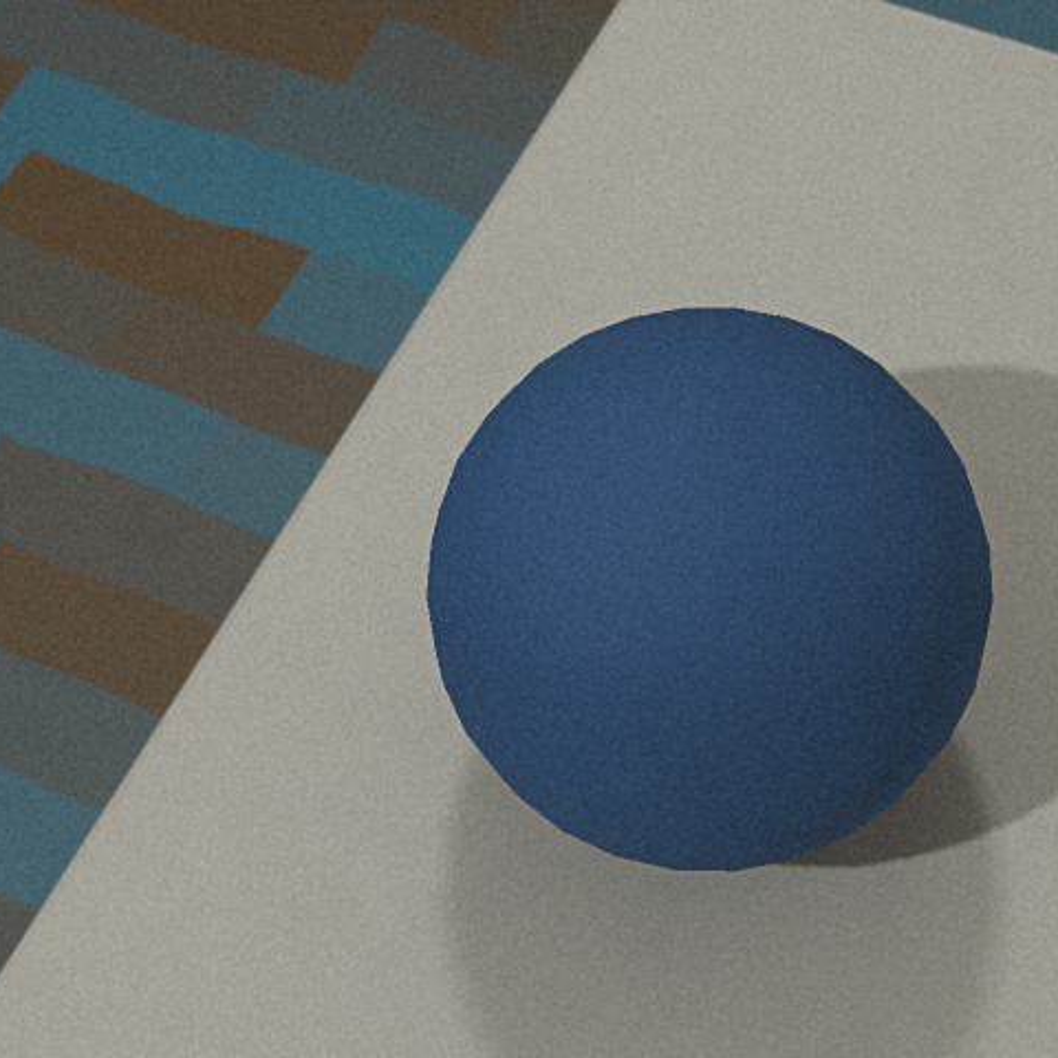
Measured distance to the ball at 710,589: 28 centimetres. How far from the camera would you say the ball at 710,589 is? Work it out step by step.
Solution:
Depth ~ 28.0 cm (from the question)
There's nothing to calculate: the depth is 28.0 cm.
